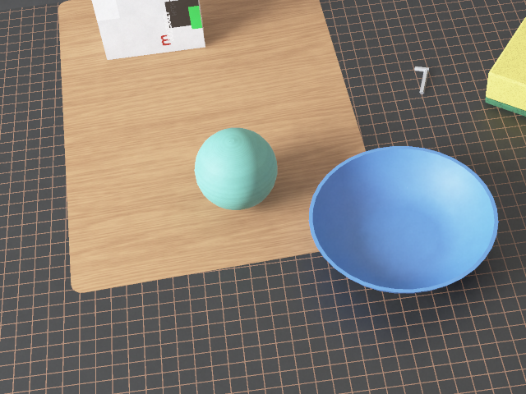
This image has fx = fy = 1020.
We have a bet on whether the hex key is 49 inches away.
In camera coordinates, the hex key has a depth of 37.2 inches.
